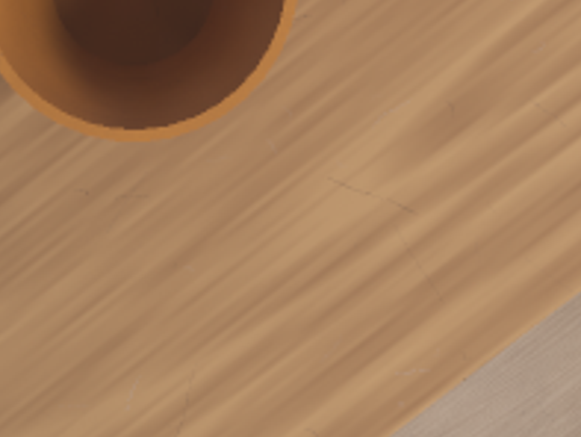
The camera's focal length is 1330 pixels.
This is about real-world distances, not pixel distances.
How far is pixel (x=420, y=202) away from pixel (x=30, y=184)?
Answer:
12.4 centimeters
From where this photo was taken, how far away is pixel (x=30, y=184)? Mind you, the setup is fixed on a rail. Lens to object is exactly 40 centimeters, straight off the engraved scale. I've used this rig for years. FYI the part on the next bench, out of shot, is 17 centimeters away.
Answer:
40 centimeters
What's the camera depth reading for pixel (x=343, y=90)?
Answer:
40.7 centimeters
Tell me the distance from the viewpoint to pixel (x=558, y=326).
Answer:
115.7 centimeters
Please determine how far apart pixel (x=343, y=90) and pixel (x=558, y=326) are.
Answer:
78.9 centimeters
